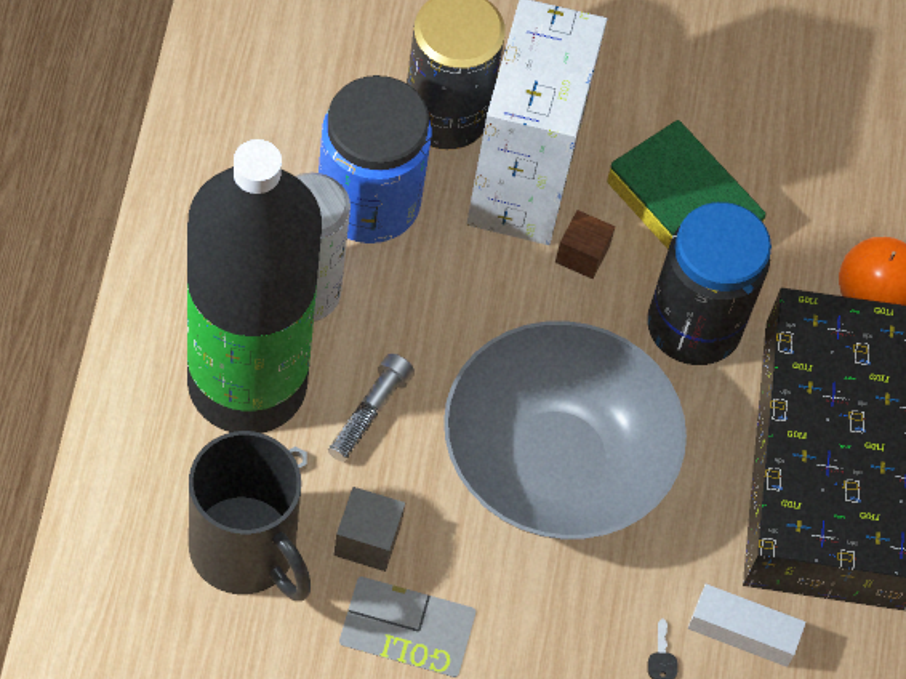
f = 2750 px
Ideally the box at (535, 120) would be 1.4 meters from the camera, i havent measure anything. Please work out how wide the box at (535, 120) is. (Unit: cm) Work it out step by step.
Depth ≈ 191.8 cm
Edges: (488, 109), (578, 131)
Apparent span = √((578 − 488)² + (131 − 109)²) = 93 px
Actual span = depth × apparent span / focal length = 191.8 × 93 / 2750 = 6.5 cm
